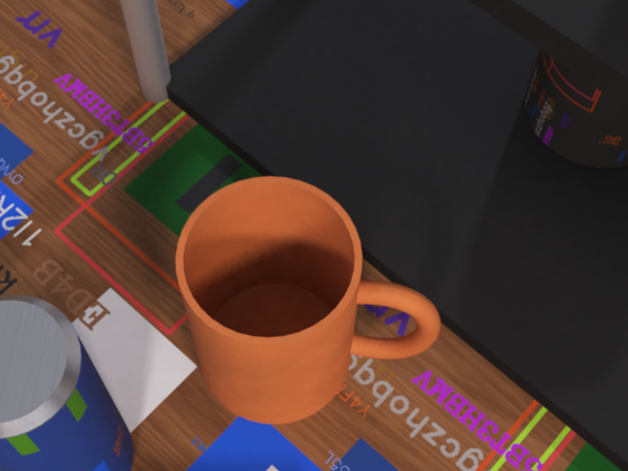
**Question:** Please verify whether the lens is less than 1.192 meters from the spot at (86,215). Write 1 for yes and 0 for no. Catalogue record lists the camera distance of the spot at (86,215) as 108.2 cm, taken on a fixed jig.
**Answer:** 1

